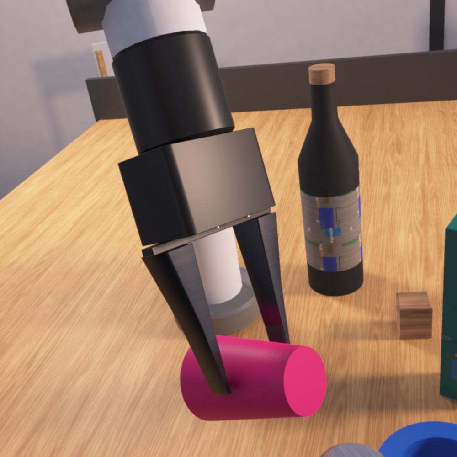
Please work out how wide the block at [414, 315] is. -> 40 millimeters.
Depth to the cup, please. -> 428 millimeters.
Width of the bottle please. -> 74 millimeters.
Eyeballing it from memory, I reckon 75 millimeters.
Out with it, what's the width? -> 74 millimeters.
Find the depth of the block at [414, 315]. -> 700 millimeters.
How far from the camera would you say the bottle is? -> 740 millimeters.
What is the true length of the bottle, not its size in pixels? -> 306 millimeters.
